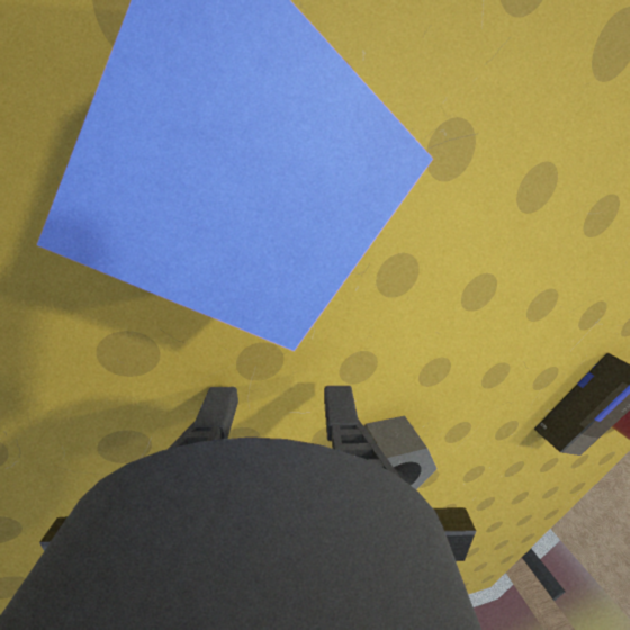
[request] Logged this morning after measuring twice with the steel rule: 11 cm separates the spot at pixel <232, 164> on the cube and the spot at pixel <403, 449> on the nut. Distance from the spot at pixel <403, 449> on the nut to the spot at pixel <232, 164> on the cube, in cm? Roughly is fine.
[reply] 11 cm
